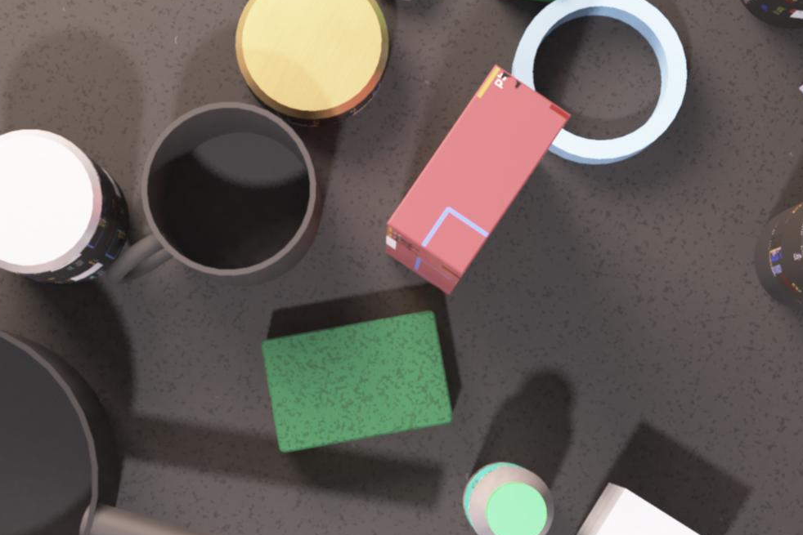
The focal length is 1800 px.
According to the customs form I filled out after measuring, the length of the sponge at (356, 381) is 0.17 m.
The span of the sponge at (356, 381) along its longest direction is 0.17 m.
